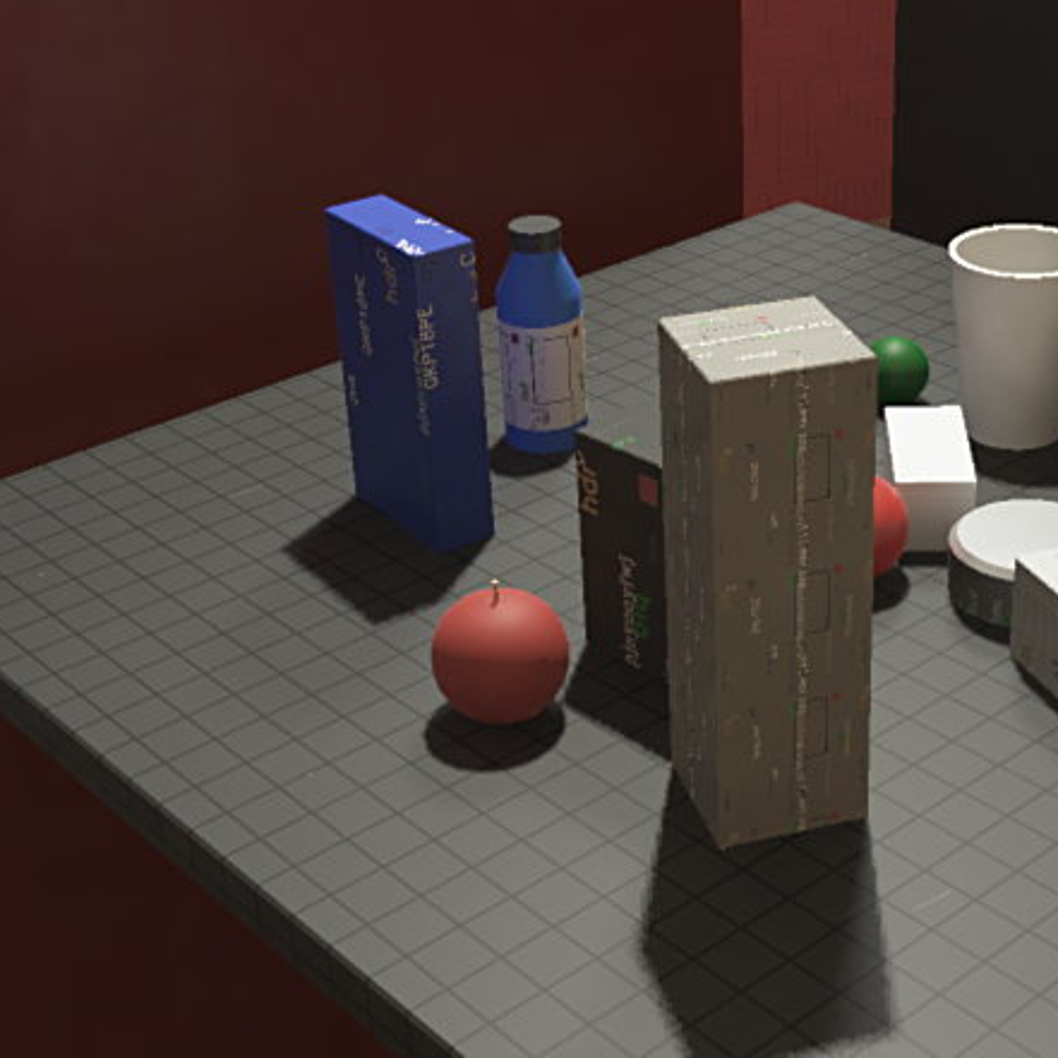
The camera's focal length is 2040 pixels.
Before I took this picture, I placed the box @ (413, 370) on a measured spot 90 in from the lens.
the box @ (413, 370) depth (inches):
90
